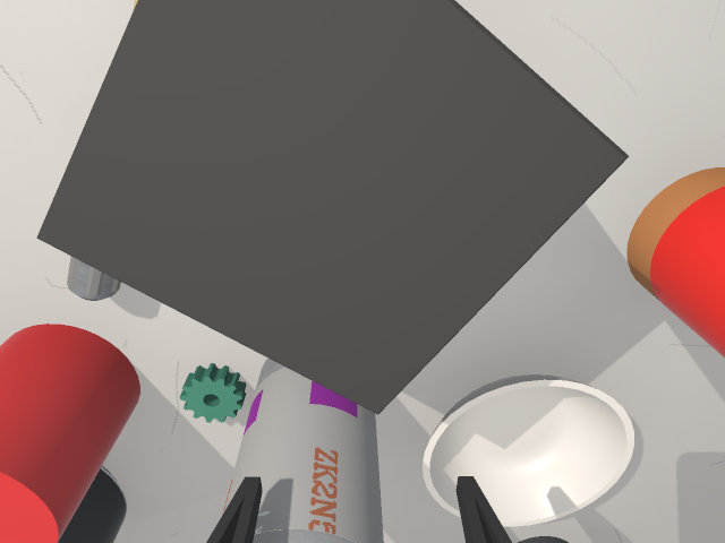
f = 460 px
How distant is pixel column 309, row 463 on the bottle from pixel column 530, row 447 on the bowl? ~124mm
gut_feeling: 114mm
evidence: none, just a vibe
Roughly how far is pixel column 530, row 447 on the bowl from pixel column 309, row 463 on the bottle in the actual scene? Looks like 124mm.
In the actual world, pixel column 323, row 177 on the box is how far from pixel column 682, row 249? The distance is about 120mm.
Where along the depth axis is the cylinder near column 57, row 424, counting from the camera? It's about 147mm away.
